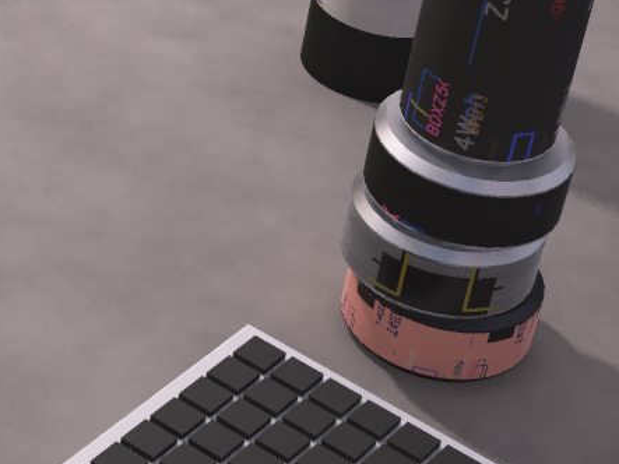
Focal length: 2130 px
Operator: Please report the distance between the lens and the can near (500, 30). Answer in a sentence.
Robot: The can near (500, 30) has a depth from the camera of 829 mm.
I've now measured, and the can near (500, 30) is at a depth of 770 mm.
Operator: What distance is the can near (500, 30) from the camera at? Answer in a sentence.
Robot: The scene depth at the can near (500, 30) is 770 mm.
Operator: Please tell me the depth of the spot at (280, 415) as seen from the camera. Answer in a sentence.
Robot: The distance between the lens and the spot at (280, 415) is 801 mm.
